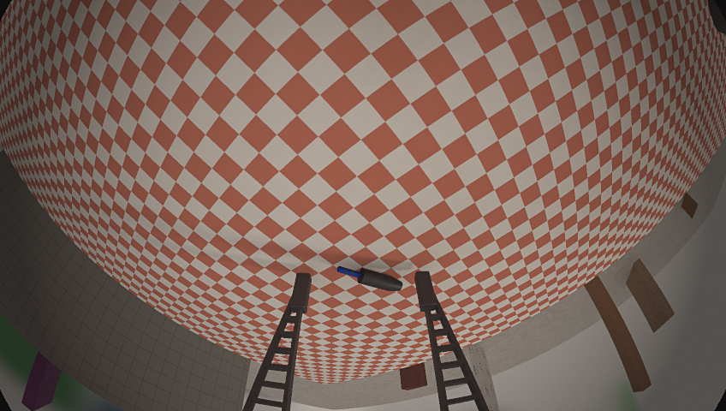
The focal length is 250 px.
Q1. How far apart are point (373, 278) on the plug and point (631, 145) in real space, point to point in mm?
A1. Around 185 millimetres.

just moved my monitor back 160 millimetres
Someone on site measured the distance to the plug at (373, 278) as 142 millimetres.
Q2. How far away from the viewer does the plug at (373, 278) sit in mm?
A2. 142 millimetres from the camera.

